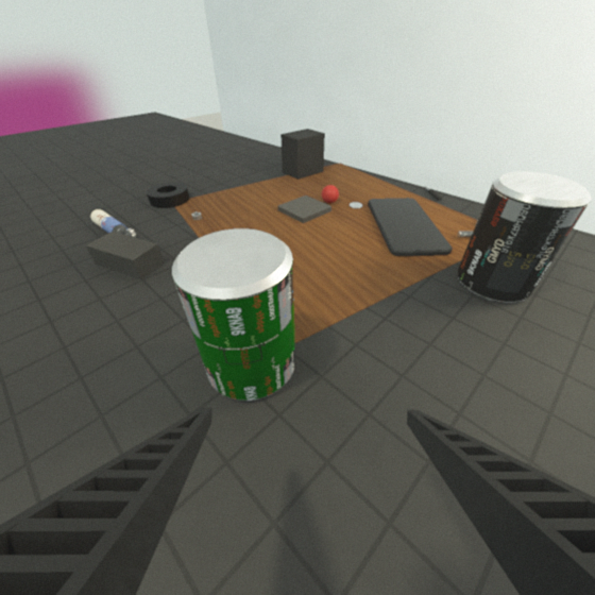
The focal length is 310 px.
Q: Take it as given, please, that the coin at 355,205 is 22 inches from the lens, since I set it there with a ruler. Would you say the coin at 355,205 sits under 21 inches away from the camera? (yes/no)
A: no
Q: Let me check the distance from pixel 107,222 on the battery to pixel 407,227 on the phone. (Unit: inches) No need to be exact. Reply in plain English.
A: Between pixel 107,222 on the battery and pixel 407,227 on the phone, the distance is 18 inches.
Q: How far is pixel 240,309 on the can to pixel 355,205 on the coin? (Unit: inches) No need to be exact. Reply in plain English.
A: The 3D distance between pixel 240,309 on the can and pixel 355,205 on the coin comes to 17 inches.
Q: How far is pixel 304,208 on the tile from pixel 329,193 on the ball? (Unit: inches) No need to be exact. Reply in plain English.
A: Pixel 304,208 on the tile and pixel 329,193 on the ball are 2 inches apart.
